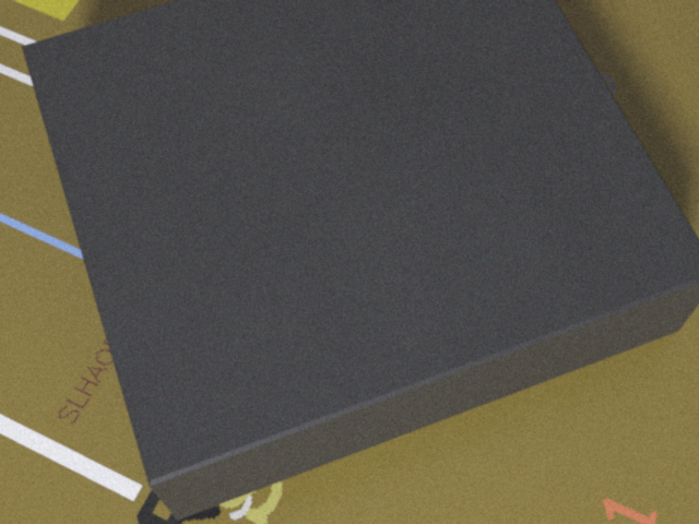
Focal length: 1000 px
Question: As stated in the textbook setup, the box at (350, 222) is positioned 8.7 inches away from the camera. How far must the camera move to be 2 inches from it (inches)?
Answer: 6.7 inches

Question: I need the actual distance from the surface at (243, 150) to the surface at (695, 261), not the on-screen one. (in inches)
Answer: 4.1 inches

